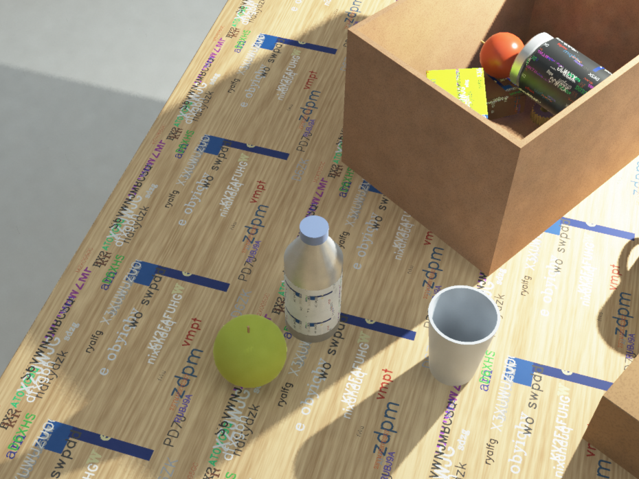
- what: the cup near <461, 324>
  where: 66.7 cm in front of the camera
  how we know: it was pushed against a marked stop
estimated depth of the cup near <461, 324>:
66.7 cm
